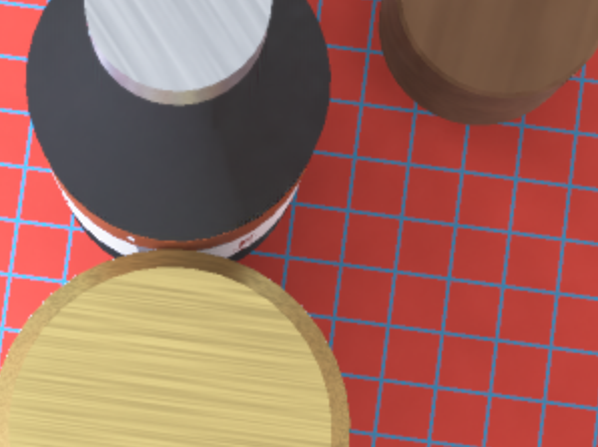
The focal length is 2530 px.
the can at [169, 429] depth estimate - 516 mm
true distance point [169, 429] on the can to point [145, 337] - 19 mm
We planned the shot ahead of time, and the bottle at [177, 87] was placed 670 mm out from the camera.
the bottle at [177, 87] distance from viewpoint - 670 mm
